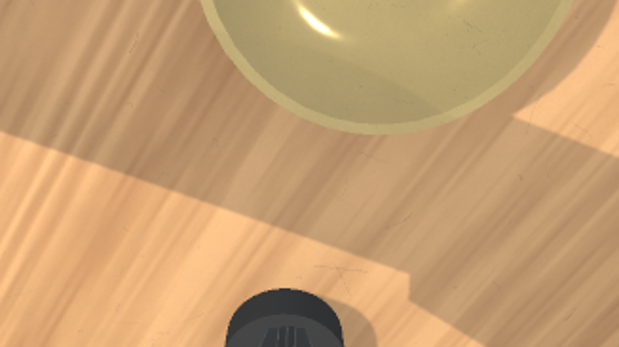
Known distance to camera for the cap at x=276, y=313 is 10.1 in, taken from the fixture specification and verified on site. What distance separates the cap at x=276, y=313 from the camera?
That's 10.1 in.
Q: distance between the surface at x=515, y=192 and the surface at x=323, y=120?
4.3 in
